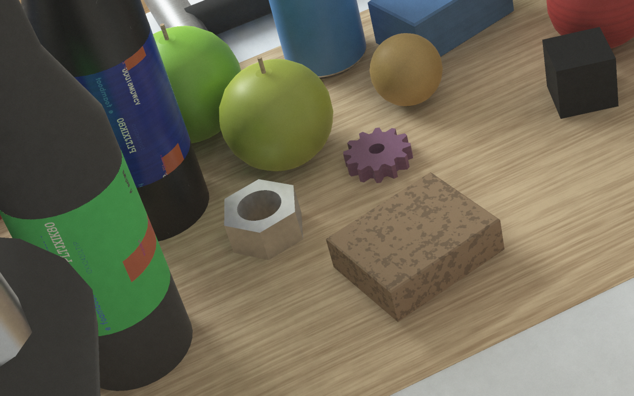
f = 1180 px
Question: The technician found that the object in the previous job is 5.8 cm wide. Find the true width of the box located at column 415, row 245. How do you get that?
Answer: Distance: about 59.1 cm
Endpoints: (355, 284), (475, 203)
Span in the image = sqrt((475 - 355)^2 + (284 - 203)^2) = 145 px
Real span = distance * span in the image / focal length = 59.1 * 145 / 1180 = 7.3 cm
